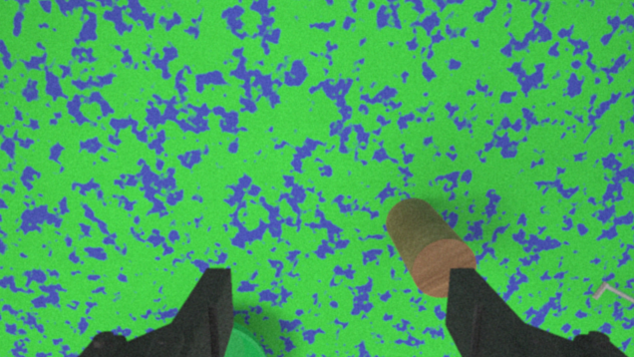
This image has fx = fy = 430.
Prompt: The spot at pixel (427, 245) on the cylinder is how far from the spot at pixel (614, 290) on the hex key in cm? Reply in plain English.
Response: My estimate is 20.3 centimetres.

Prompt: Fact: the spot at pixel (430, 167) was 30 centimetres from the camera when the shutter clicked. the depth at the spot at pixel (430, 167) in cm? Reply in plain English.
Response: The camera is 30 centimetres from the spot at pixel (430, 167).

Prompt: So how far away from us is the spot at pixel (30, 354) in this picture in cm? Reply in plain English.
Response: That's 32.4 centimetres.

